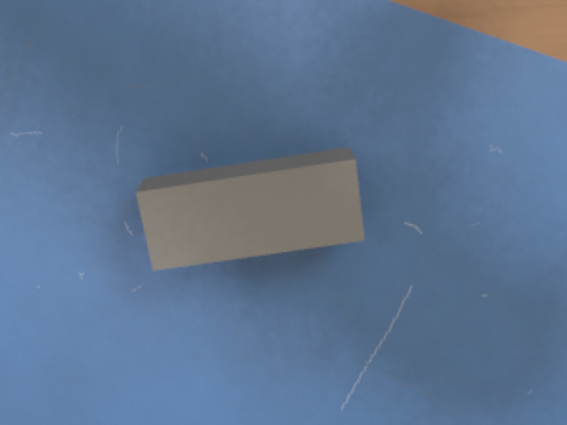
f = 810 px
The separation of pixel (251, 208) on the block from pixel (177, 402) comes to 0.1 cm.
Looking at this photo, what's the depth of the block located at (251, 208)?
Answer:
I'd say 0.298 m.
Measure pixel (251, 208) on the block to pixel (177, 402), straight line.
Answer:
0.1 cm can't be right. It looks like about 0.102 m.
